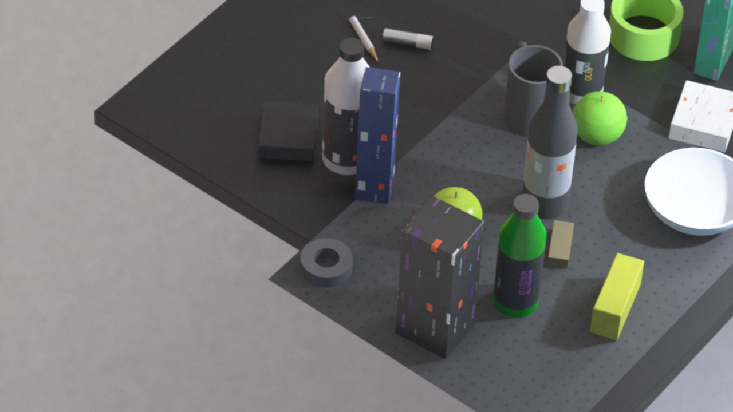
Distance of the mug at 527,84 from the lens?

3.98 m.

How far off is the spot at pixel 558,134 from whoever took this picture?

3.85 m.

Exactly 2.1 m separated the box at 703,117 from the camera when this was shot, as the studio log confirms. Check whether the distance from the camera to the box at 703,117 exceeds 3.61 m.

No.

